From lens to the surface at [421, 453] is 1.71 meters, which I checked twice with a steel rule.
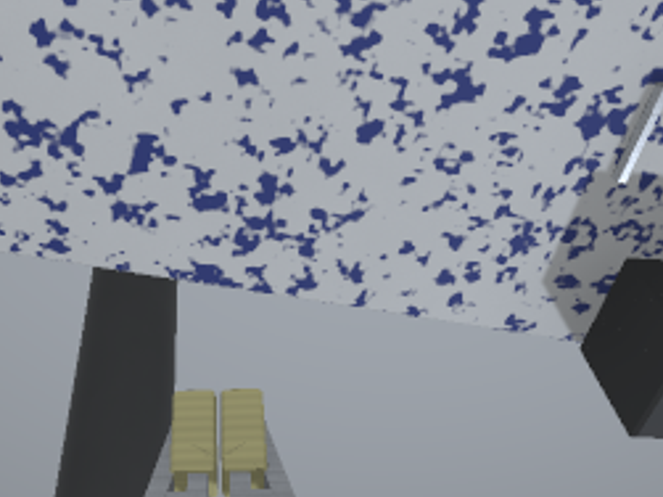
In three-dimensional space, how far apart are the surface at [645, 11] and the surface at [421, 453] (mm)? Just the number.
1564
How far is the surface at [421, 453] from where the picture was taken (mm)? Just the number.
1710
